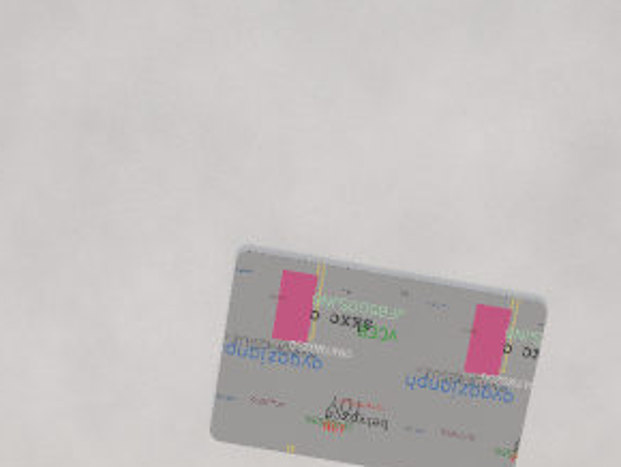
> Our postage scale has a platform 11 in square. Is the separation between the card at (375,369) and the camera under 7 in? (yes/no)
No
